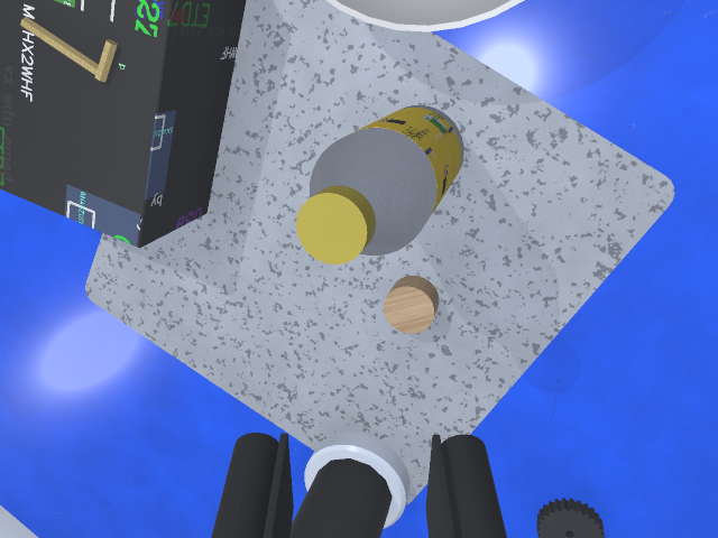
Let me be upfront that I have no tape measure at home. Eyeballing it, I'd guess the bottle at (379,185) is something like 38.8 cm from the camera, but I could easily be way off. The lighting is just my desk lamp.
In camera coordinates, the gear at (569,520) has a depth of 44.9 cm.
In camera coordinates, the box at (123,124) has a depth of 35 cm.
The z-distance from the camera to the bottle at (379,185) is 25 cm.
